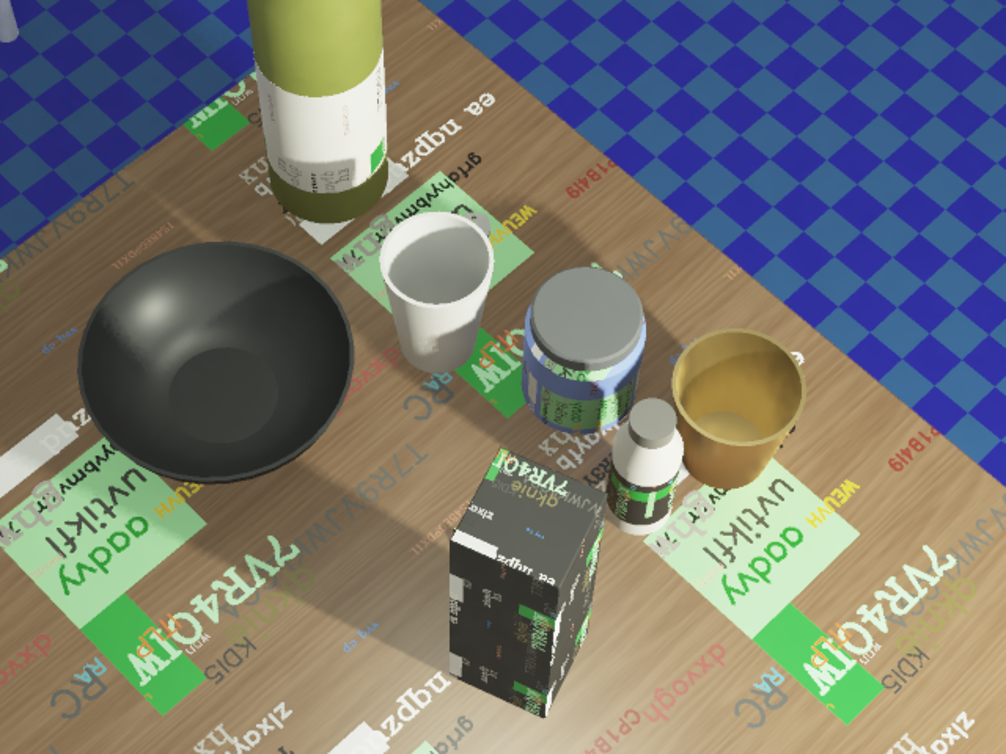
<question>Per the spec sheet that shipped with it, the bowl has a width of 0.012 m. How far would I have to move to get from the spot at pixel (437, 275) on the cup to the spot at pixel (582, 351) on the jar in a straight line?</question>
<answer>0.15 m</answer>
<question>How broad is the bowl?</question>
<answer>I think there's been a mix-up: it looks like 0.19 m, not 0.012 m.</answer>
